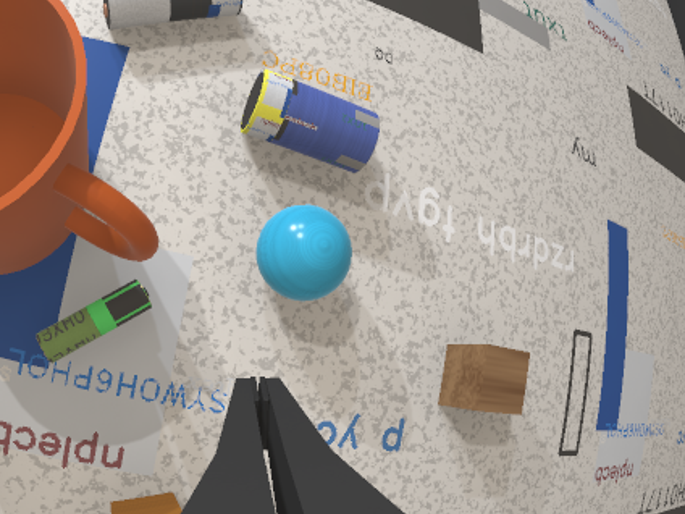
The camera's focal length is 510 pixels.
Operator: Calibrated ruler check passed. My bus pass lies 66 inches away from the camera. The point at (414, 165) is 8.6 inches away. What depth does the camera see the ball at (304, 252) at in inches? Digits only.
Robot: 6.1
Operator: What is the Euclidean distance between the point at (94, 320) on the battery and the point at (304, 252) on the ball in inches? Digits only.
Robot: 2.7
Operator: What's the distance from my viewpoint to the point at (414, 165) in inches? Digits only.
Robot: 8.6
